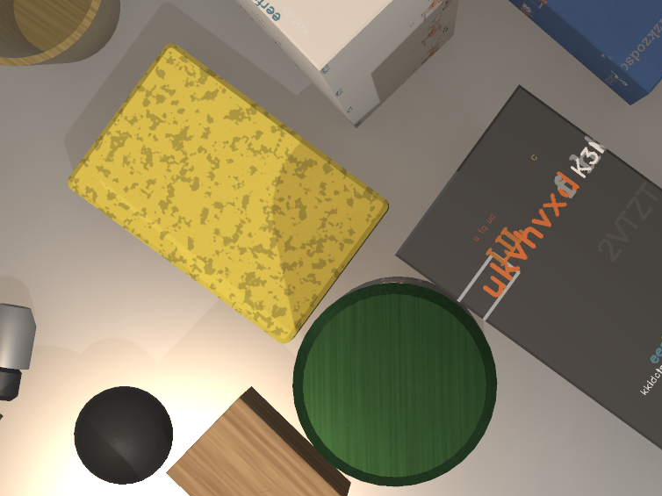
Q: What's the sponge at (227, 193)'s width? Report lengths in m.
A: I'd put it at 0.072 meters.
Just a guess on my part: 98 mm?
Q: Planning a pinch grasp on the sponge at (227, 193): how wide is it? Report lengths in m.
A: 0.072 meters
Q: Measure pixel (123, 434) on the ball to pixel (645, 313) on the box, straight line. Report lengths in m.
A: About 0.267 meters apart.
